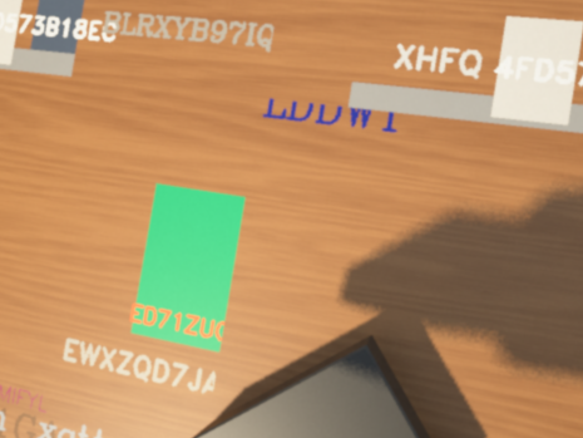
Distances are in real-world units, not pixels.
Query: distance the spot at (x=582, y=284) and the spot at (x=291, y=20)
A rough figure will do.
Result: 14 cm
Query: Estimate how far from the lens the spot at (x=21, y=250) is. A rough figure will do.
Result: 24 cm
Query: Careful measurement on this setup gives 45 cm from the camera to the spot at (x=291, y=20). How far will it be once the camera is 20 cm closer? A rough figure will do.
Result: 25 cm
